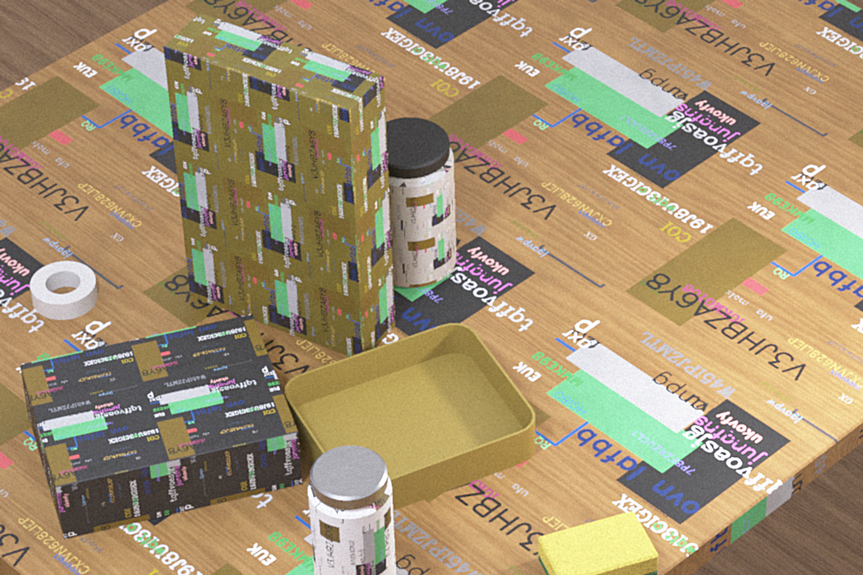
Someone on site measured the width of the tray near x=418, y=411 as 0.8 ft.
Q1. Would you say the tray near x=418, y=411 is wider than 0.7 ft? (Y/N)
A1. Y.

